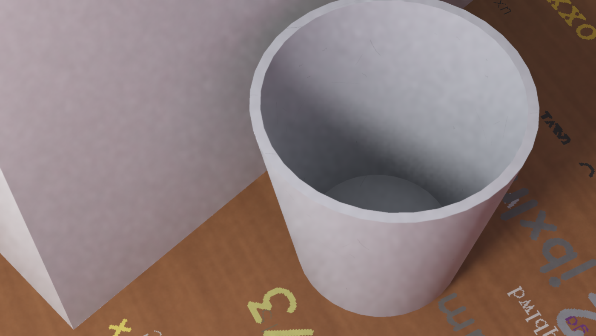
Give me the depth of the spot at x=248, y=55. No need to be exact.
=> 31 cm
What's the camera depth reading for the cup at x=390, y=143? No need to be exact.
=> 35 cm
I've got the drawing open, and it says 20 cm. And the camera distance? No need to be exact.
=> 20 cm
